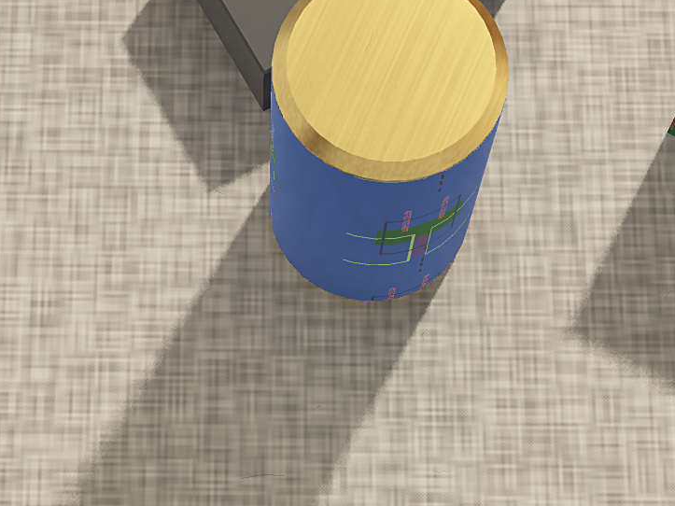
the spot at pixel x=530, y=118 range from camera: 71 cm.
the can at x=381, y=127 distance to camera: 57.6 cm.
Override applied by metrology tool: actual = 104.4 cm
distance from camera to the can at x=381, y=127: 104.4 cm.
